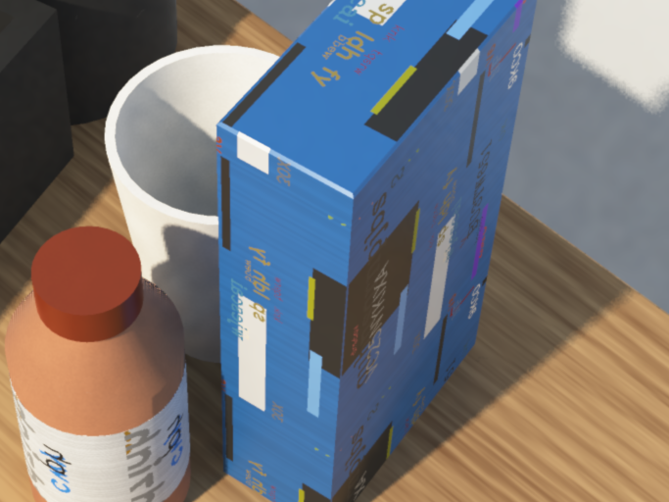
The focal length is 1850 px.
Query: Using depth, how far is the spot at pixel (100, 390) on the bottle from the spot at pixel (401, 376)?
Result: About 0.099 m
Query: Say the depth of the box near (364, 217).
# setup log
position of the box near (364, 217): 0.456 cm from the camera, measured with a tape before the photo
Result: 0.456 cm can't be right. It looks like about 0.456 m.
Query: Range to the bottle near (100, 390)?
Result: About 0.51 m
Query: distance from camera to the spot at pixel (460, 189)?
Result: About 0.518 m
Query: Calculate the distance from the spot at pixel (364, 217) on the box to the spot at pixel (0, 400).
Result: About 0.197 m
